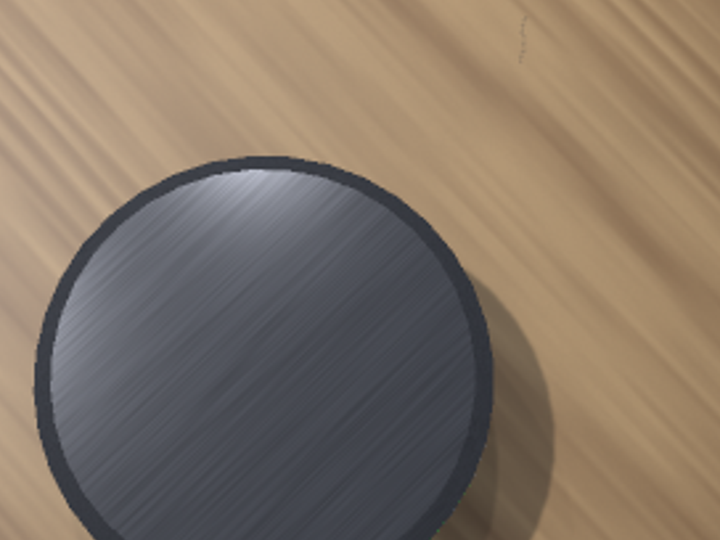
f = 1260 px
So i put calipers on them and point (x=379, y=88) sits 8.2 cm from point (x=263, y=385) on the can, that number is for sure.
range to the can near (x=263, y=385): 22.8 cm
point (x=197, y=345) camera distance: 22.9 cm
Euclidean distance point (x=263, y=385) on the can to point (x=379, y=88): 8.2 cm
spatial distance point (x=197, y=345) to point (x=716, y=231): 11.7 cm
